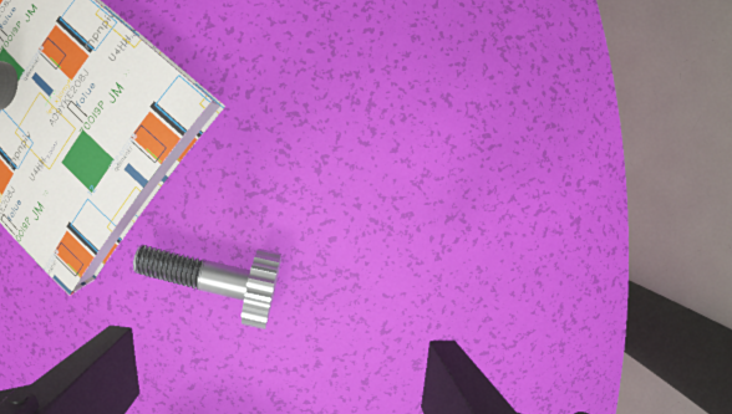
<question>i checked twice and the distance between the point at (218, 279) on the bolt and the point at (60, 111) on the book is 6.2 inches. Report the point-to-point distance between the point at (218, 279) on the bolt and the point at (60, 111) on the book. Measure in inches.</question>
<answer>6.2 inches</answer>
